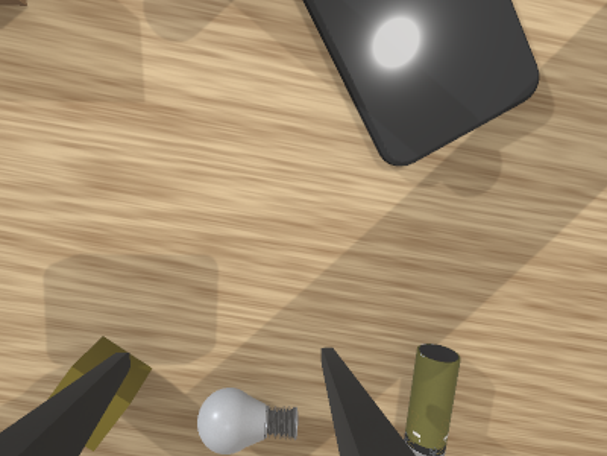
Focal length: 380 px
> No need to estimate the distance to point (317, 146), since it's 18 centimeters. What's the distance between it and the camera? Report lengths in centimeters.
18 centimeters.
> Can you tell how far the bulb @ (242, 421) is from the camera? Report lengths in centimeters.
Approx. 17.3 centimeters.
